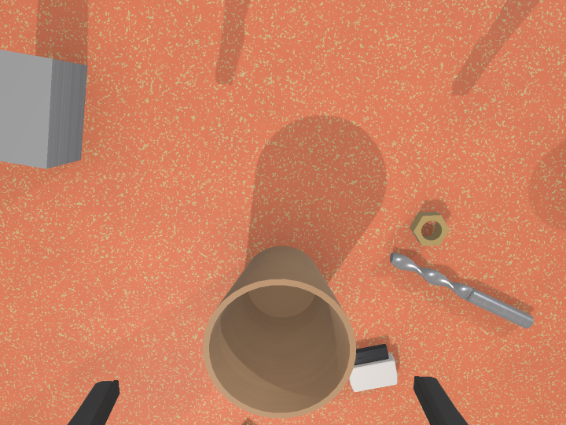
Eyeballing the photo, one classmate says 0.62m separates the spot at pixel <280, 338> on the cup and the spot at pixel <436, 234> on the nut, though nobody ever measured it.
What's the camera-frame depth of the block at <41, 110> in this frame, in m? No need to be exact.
0.24
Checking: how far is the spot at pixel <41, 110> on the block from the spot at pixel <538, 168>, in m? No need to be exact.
0.29
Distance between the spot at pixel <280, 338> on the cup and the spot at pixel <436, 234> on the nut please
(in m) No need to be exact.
0.12
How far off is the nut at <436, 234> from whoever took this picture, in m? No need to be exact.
0.29
